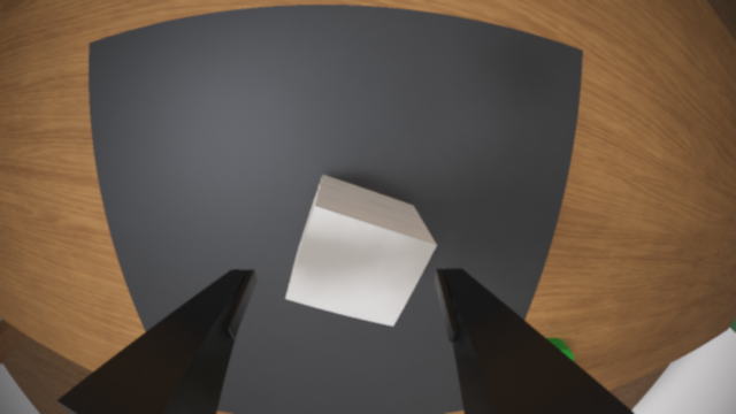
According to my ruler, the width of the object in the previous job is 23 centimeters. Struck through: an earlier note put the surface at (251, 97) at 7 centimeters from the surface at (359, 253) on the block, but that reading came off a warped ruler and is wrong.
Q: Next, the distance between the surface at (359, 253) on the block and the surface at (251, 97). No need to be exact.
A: 10 centimeters
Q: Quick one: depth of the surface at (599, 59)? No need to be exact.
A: 16 centimeters
